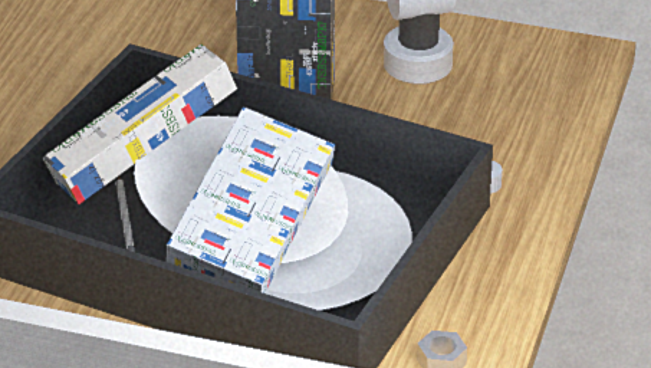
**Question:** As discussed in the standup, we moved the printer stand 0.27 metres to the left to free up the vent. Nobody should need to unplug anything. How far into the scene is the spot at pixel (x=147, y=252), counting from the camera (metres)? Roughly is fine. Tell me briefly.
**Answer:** Estimated at 2 metres.

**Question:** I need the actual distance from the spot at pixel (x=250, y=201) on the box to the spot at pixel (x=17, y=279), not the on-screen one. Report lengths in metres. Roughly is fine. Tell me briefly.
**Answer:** I get 0.2 metres.

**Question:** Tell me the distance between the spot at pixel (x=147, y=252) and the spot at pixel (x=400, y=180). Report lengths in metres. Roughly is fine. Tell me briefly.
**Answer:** ~0.3 metres

